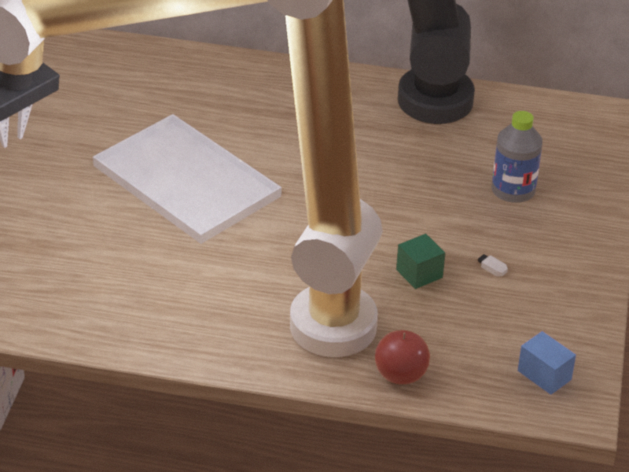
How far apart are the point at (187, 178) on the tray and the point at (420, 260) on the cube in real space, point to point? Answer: It's about 0.4 m.
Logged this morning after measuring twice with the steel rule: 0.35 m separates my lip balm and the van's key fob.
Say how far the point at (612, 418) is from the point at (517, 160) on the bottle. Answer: 0.45 m or so.
